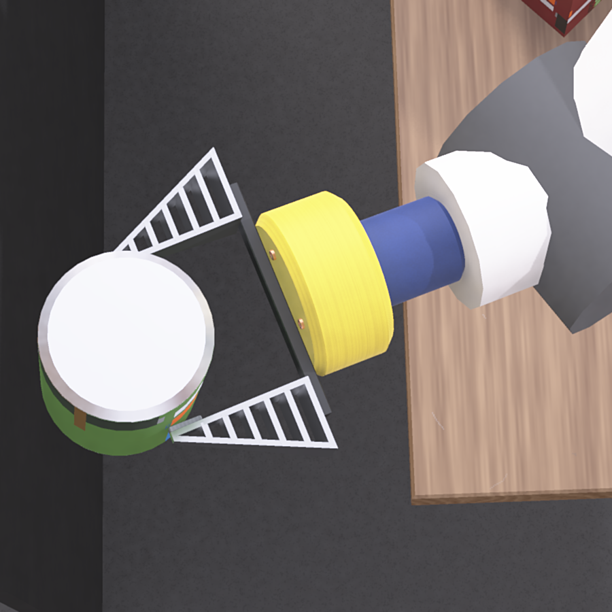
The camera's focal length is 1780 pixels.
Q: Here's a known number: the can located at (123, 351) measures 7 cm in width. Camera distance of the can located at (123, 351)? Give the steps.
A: Real size = 7.0 cm, as given
Edges: (39, 353), (212, 353)
Size in the image = 212 - 39 = 173 px
Distance from the camera = focal length * real size / size in the image = 1780 * 7.0 / 173 = 72.0 cm
